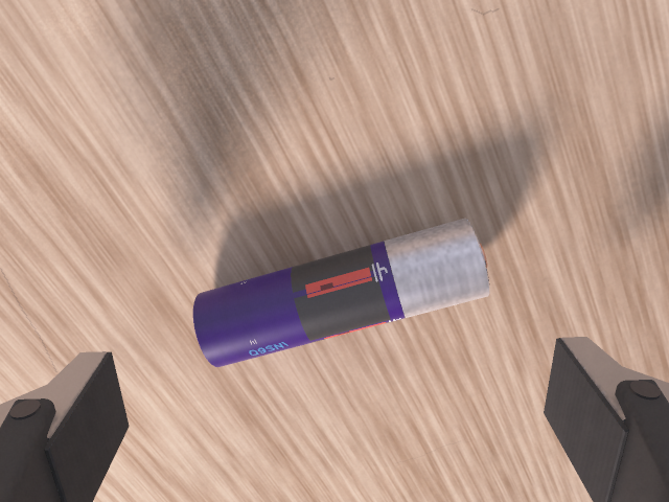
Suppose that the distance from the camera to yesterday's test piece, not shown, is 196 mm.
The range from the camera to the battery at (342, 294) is 112 mm.
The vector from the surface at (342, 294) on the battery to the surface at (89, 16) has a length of 76 mm.
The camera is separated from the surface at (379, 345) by 138 mm.
